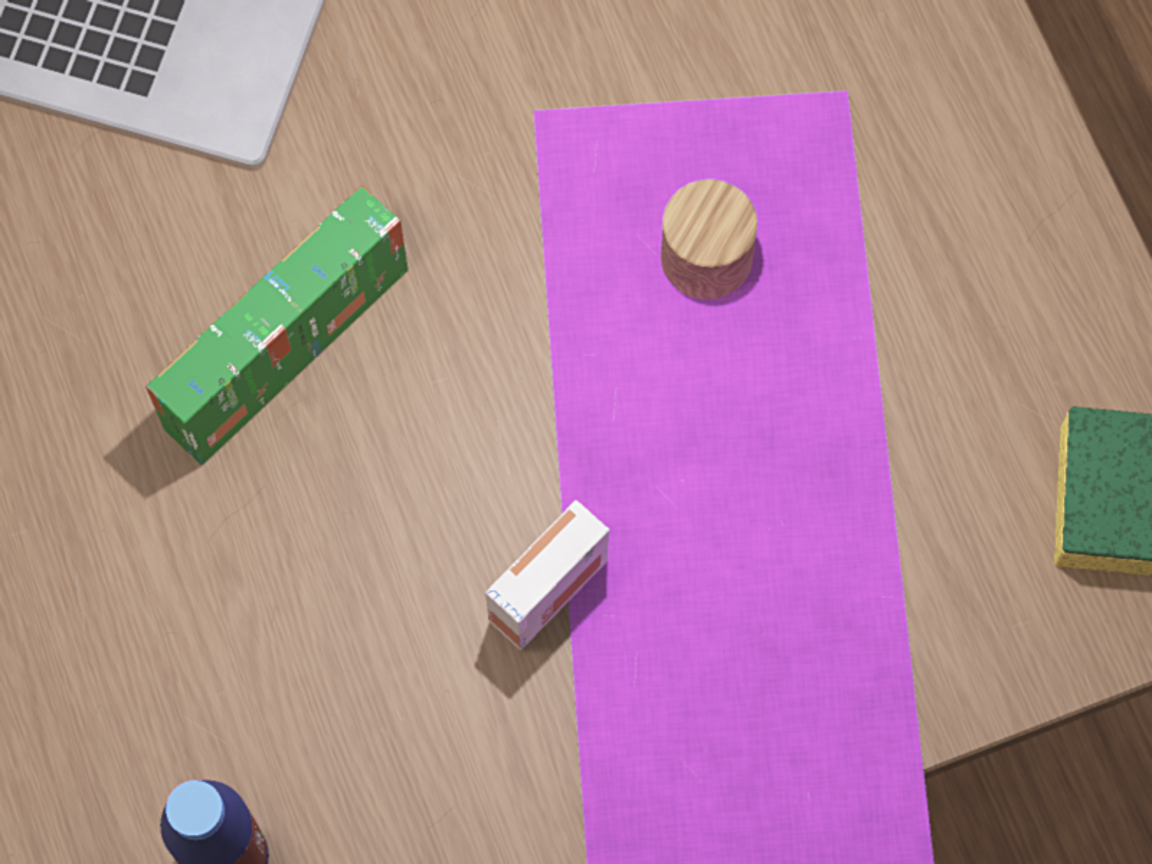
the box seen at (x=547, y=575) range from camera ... 162 centimetres
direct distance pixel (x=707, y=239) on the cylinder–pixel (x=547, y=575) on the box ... 24 centimetres
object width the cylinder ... 6 centimetres
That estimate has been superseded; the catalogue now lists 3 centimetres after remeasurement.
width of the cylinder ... 3 centimetres
